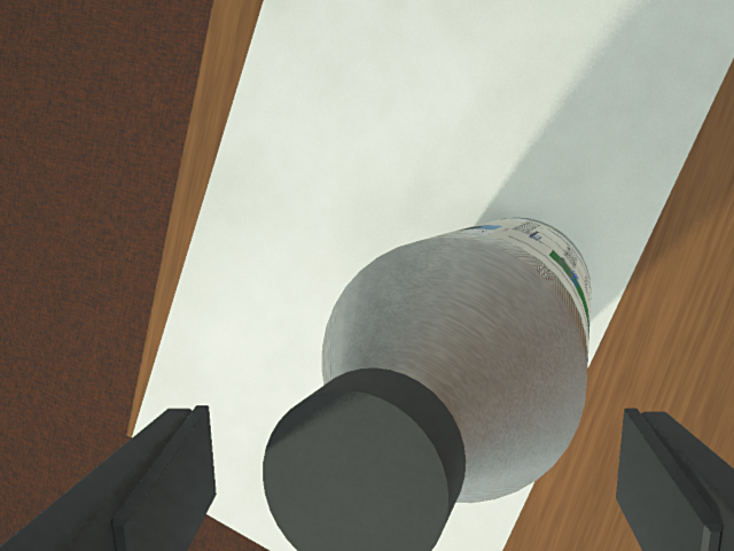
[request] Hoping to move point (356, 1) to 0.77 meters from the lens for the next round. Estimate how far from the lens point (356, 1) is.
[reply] 0.305 meters
